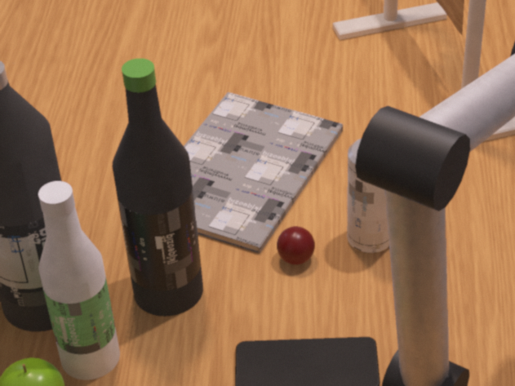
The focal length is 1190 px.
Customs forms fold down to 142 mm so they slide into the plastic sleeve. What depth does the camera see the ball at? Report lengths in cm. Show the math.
Actual size ≈ 4.1 cm
Edge pixels: (277, 245), (314, 245)
Size in pixels = 314 - 277 = 37 px
Depth = focal length × actual size / size in pixels = 1190 × 4.1 / 37 = 131.9 cm
